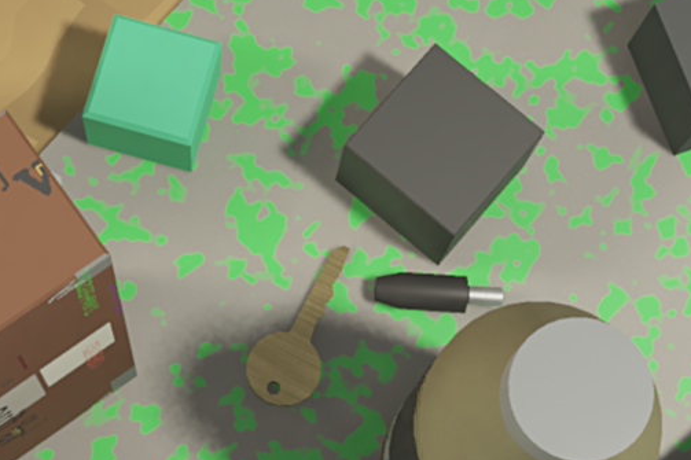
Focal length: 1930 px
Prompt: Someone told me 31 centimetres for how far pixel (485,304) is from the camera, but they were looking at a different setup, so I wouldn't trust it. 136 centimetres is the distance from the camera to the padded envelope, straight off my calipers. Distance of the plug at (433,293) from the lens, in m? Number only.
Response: 0.552

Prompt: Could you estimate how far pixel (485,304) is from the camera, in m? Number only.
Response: 0.557

